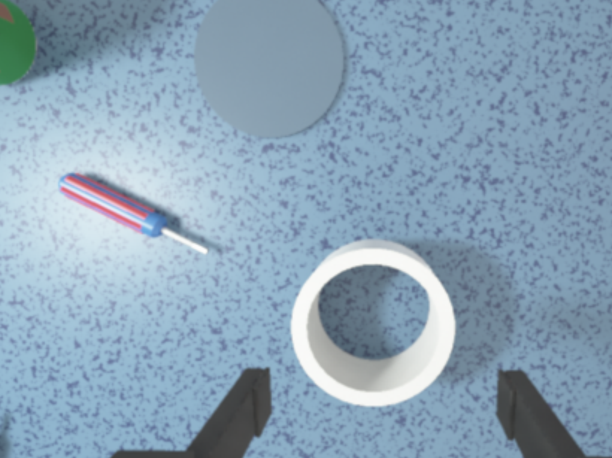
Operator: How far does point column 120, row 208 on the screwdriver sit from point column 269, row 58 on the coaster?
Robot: Between point column 269, row 58 on the coaster and point column 120, row 208 on the screwdriver, the distance is 132mm.
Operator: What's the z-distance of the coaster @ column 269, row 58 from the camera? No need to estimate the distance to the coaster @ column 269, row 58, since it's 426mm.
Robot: The depth of the coaster @ column 269, row 58 is 426mm.
